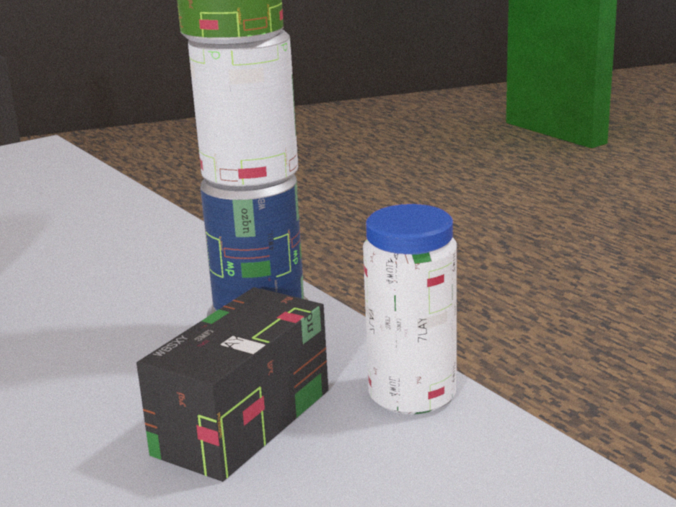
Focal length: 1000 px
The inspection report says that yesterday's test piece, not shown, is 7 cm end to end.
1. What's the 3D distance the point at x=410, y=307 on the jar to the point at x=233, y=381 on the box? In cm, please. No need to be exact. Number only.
13
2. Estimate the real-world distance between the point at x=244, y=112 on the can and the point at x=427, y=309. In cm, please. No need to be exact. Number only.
19
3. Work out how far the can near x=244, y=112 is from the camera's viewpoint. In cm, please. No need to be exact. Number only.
72
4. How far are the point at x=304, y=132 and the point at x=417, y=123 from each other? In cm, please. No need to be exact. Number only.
47
